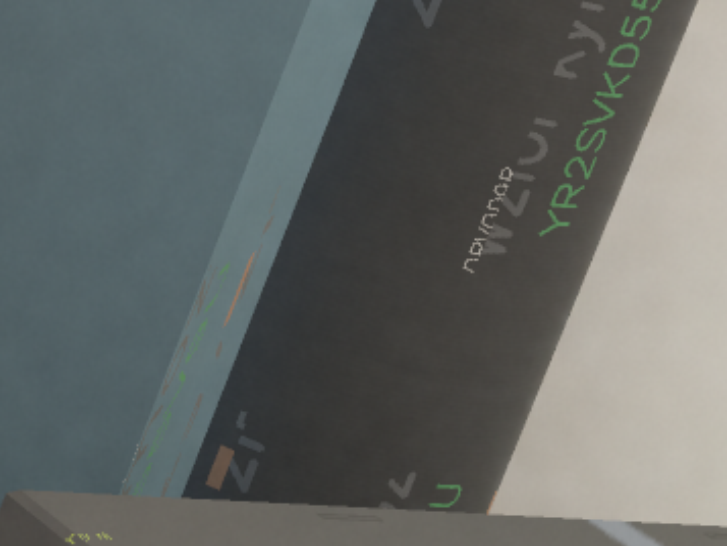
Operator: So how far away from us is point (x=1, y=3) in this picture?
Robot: About 20.8 inches
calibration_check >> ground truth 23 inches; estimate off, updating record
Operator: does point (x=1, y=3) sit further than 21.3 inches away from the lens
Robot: Yes
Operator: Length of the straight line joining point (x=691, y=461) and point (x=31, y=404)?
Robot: About 8 inches
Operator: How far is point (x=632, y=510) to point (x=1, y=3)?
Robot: About 8.5 inches
